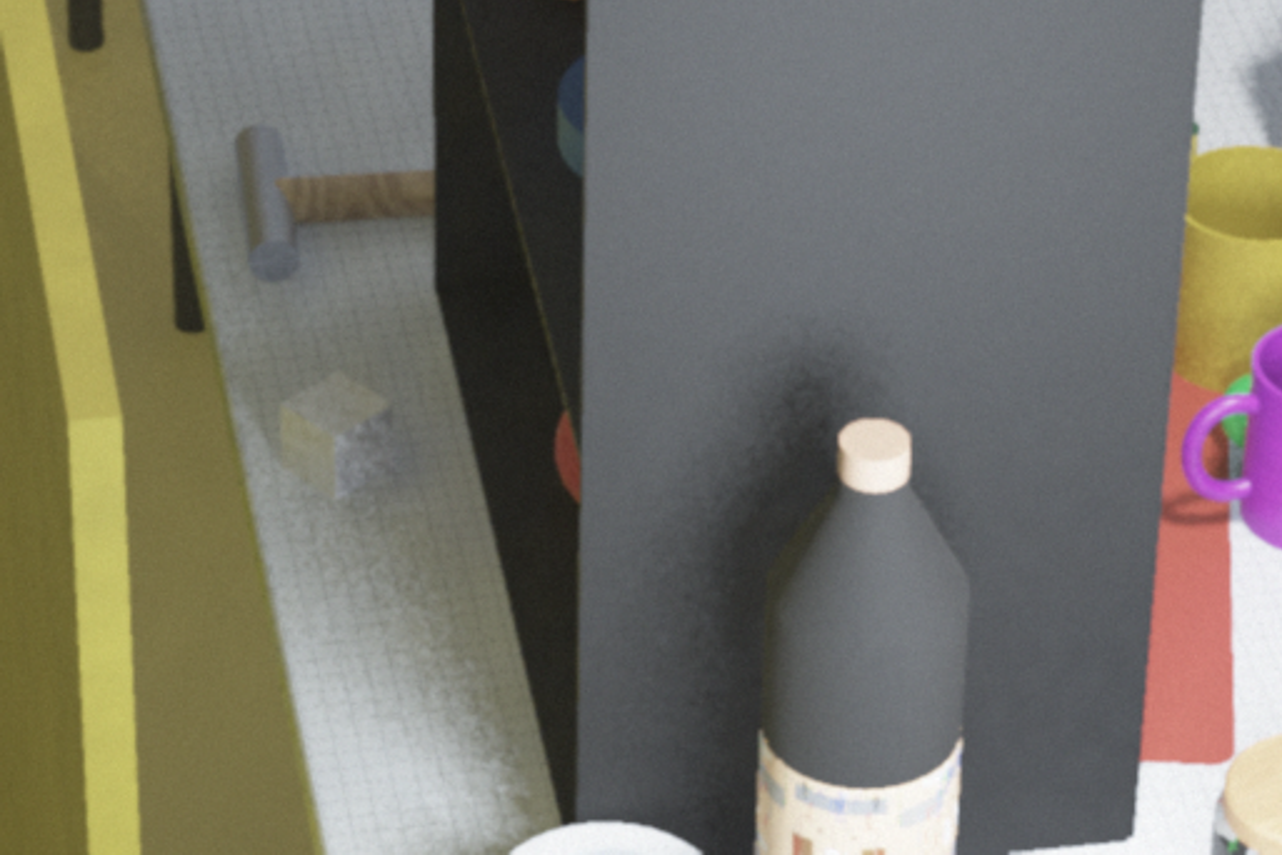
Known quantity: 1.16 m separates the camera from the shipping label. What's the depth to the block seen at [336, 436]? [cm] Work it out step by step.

Physical size ≈ 6.5 cm
Edges: (283, 466), (390, 405)
Size in the image = sqrt((390 - 283)^2 + (466 - 405)^2) = 123 px
Focal length ≈ 6020 px
Distance from the camera = focal length * physical size / size in the image = 6020 * 6.5 / 123 = 318.1 cm
